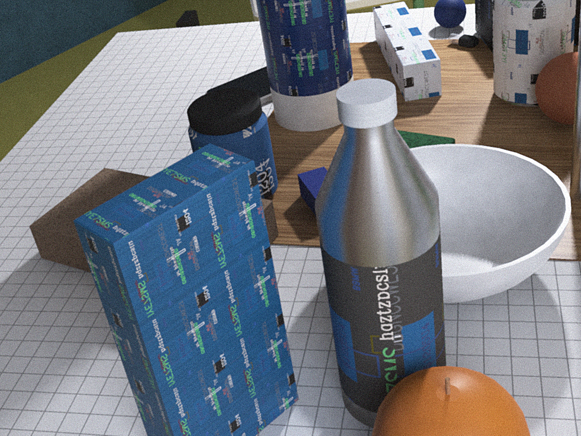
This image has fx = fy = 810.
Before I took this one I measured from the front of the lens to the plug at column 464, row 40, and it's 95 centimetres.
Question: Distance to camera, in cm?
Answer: The answer is 95 cm.

